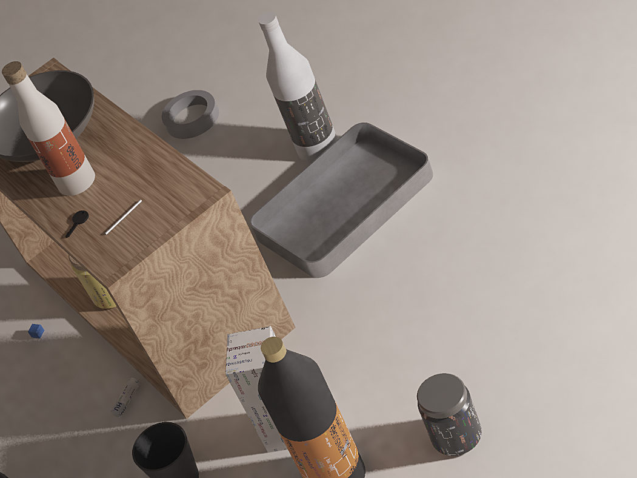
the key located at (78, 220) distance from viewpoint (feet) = 6.9
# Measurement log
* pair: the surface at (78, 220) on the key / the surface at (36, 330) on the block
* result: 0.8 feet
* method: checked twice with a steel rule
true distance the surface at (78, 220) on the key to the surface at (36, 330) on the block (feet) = 0.8
